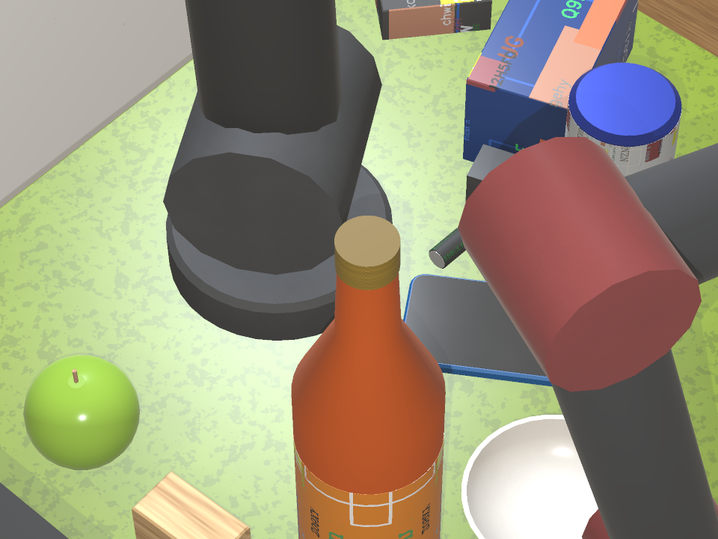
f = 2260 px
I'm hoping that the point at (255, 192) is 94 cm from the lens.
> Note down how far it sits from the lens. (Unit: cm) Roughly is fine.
127 cm.
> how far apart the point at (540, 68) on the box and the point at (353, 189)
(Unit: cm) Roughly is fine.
17 cm.
